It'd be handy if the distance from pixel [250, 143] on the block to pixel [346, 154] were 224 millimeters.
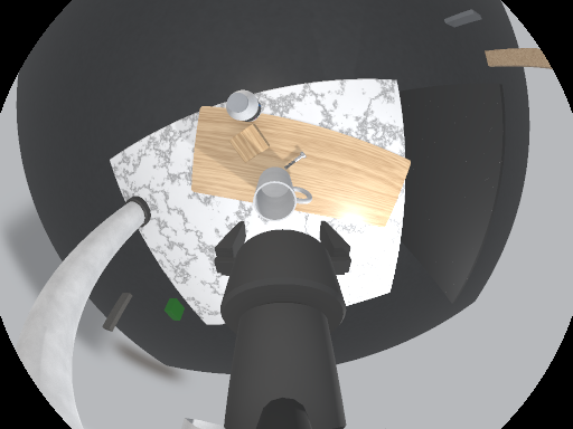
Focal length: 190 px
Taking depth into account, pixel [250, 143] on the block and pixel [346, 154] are 213 millimeters apart.
